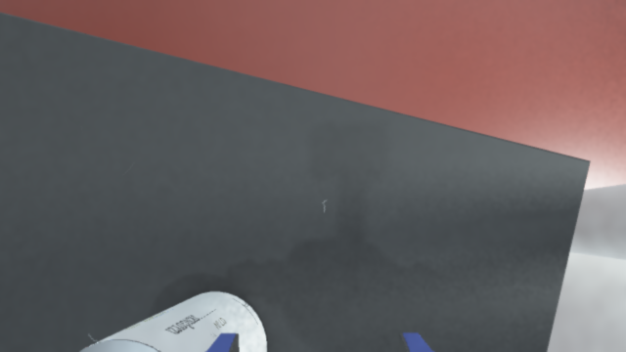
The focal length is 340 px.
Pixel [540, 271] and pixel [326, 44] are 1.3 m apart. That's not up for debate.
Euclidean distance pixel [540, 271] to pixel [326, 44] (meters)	1.3
